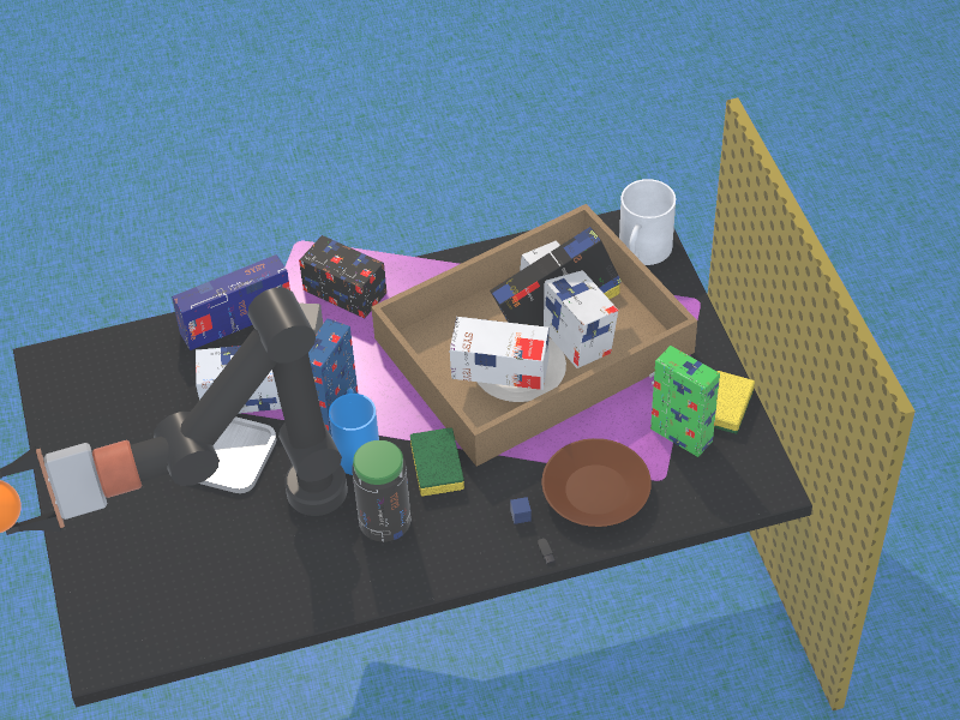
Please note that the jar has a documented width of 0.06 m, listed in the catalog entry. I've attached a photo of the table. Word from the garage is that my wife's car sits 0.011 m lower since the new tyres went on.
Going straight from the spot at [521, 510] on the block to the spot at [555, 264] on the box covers 0.32 m.
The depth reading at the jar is 2.18 m.
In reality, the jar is 0.06 m wide.
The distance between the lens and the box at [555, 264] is 2.37 m.
